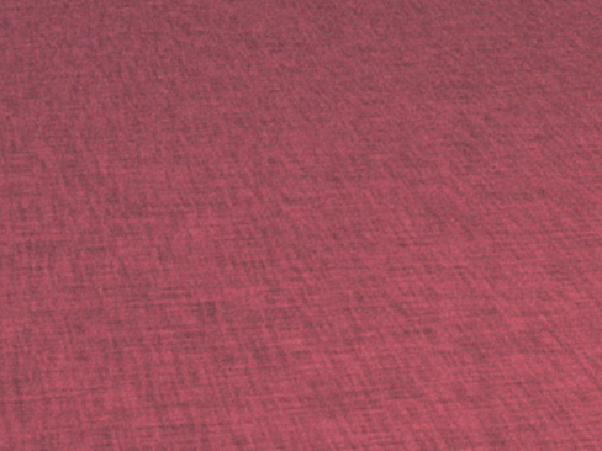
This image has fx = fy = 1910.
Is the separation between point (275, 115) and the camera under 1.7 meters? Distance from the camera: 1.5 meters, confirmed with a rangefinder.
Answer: yep
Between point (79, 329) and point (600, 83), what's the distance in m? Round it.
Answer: 0.6
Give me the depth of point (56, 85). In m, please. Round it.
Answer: 1.6
